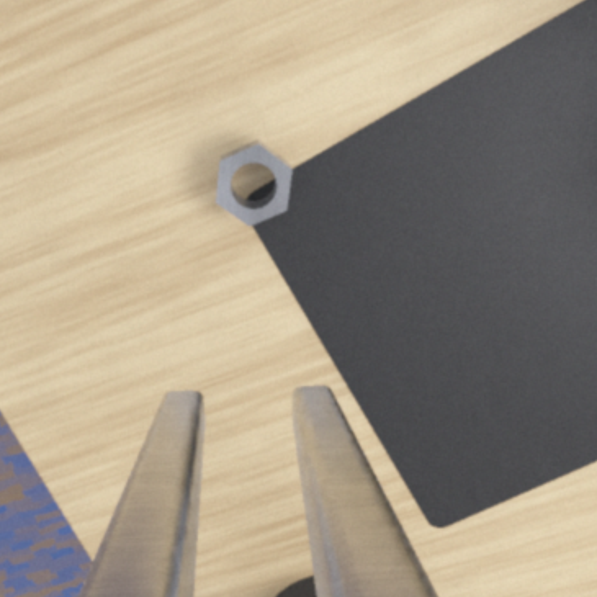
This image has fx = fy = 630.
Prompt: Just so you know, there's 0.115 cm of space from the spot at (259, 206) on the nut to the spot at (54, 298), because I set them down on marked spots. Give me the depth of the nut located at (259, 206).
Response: roughly 0.285 metres

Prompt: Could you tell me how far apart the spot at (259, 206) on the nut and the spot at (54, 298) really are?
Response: That 0.115 cm doesn't fit this picture. I'd estimate 0.115 metres.

